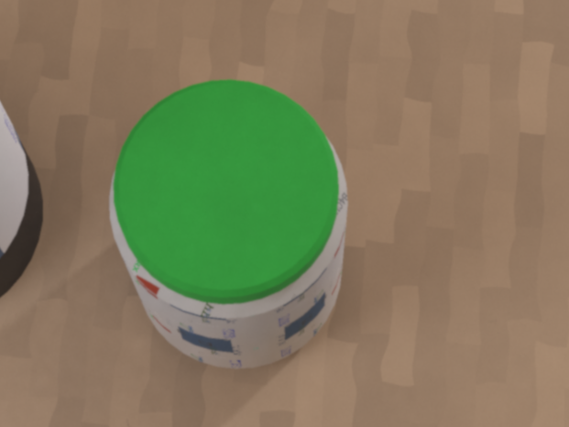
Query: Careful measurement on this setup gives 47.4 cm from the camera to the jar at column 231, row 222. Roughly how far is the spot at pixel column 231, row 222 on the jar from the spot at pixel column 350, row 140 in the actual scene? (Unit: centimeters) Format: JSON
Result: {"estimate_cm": 12.2}
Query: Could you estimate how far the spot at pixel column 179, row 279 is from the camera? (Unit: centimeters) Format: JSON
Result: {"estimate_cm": 47}
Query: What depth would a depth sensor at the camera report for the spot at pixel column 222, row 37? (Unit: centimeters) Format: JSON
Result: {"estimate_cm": 59.7}
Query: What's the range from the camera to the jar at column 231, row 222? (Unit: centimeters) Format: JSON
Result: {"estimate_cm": 47.4}
